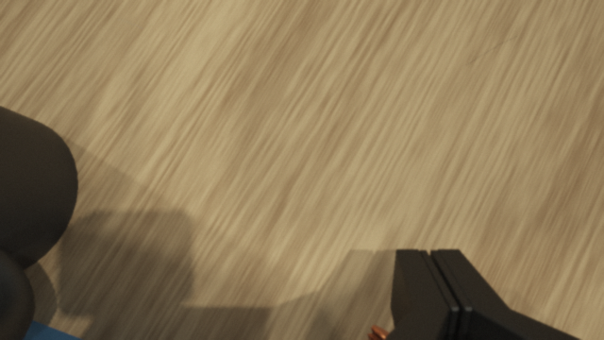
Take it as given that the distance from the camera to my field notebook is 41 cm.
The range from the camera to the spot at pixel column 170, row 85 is 14.4 cm.
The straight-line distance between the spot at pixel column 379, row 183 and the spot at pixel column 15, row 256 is 13.1 cm.
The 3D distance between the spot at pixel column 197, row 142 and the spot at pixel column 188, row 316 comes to 6.5 cm.
